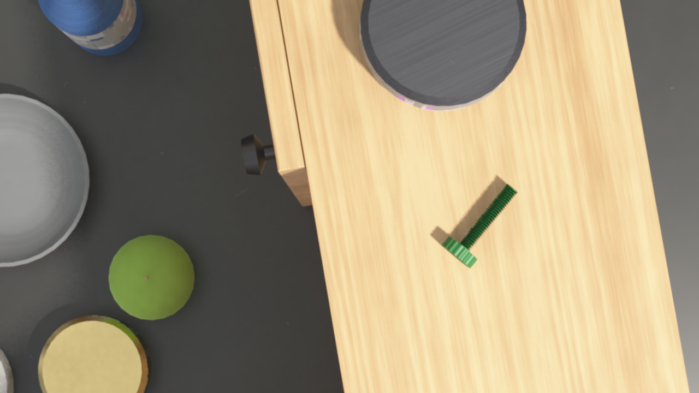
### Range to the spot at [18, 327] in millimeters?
Roughly 1413mm.

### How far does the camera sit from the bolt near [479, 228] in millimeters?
I'd say 920mm.

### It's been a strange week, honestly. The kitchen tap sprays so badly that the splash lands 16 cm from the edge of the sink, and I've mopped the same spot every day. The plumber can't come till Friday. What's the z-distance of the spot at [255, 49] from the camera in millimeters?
1423mm from the camera.

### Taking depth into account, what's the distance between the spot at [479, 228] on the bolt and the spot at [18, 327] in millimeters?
Straight line: 600mm.

